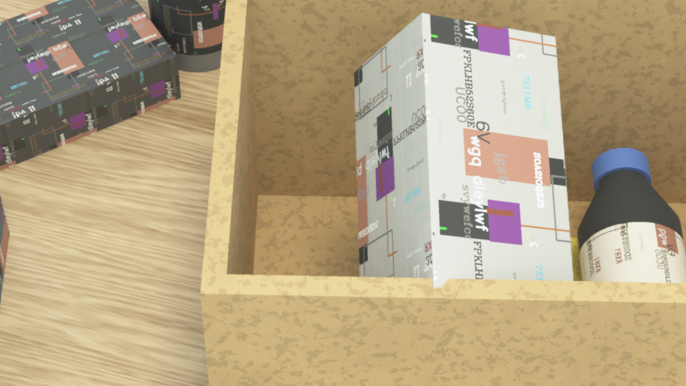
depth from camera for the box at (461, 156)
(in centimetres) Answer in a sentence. I'd say 62.2 centimetres.
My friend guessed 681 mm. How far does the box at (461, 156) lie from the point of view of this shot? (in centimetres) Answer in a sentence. That's 62.2 centimetres.
